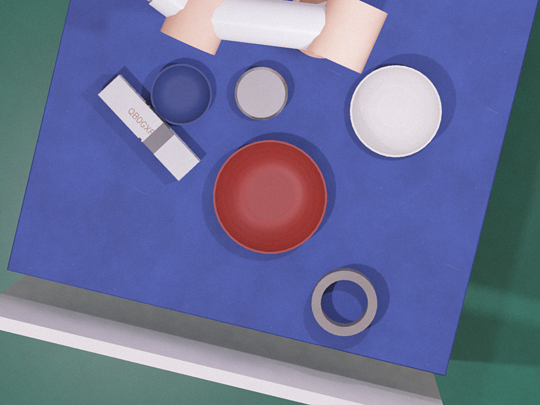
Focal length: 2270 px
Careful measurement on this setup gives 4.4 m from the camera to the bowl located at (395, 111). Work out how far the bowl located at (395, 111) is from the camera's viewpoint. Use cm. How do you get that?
Depth = 440.0 cm (as stated)
There's nothing to calculate: the depth is 440.0 cm.
